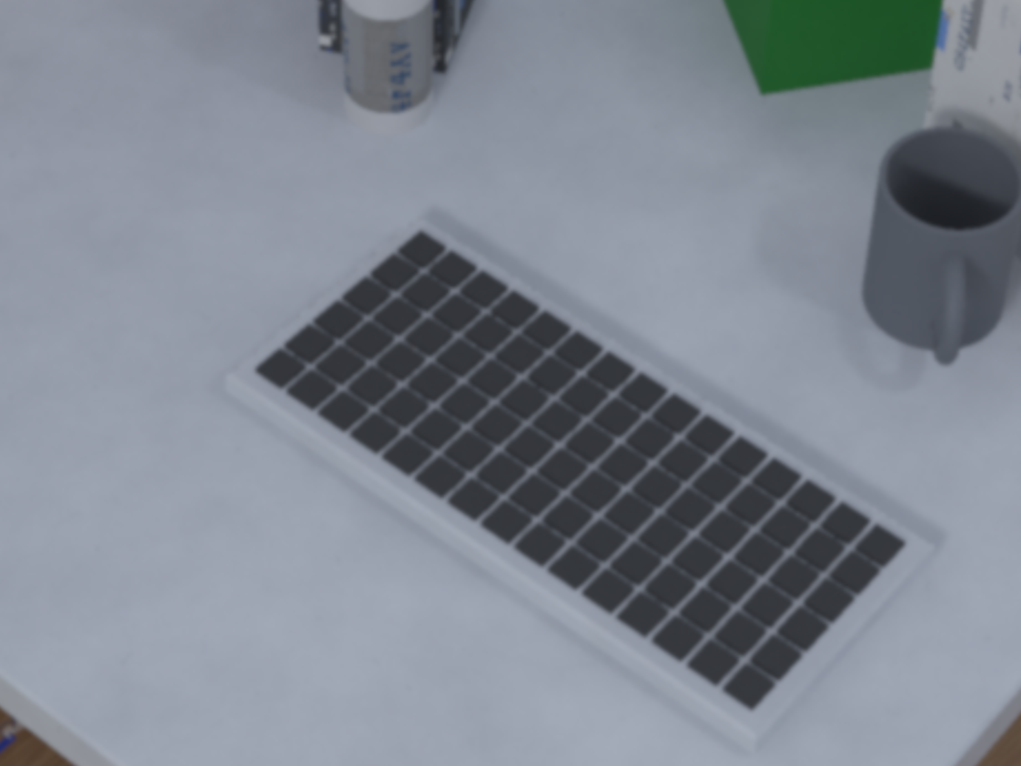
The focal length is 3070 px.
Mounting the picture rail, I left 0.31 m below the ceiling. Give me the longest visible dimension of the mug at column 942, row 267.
About 0.1 m.

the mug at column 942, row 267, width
Just about 0.07 m.

